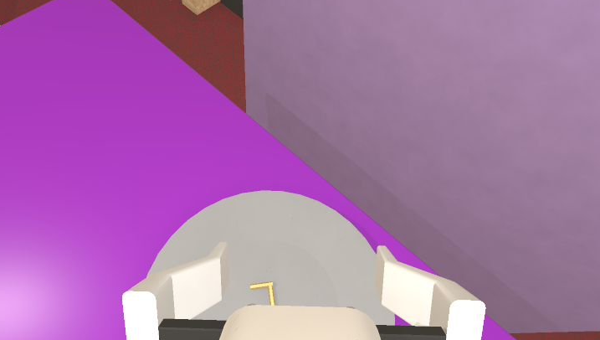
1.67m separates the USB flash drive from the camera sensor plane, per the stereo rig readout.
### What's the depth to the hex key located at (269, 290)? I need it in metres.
0.373

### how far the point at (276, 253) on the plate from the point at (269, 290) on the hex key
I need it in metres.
0.042

